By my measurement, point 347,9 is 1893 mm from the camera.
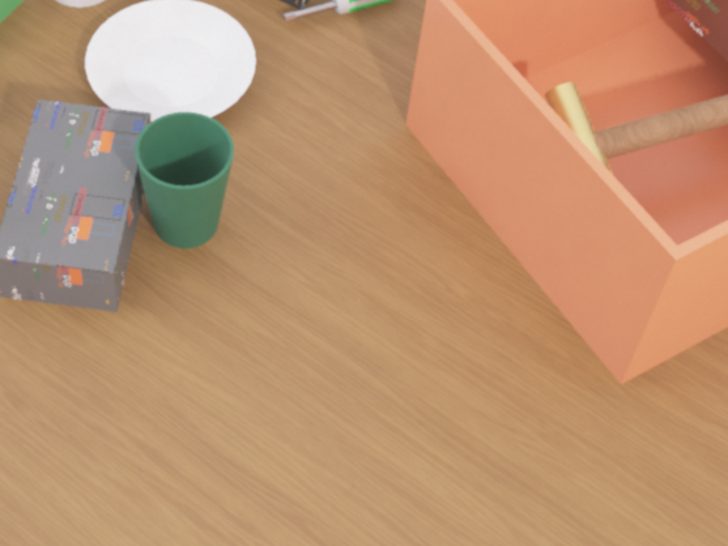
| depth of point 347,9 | 1893 mm. |
